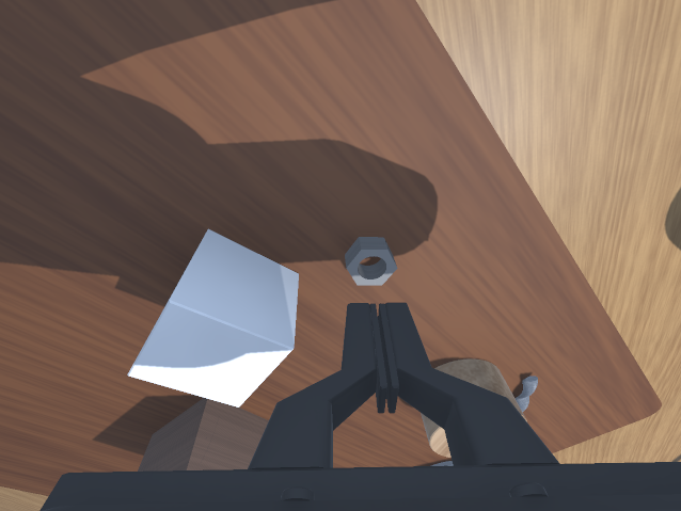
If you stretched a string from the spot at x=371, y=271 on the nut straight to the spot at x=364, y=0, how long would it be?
Straight line: 80 millimeters.

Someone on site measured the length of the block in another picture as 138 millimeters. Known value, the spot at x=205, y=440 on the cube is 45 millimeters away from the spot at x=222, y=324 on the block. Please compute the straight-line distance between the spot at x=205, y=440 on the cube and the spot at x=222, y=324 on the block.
I get 45 millimeters.

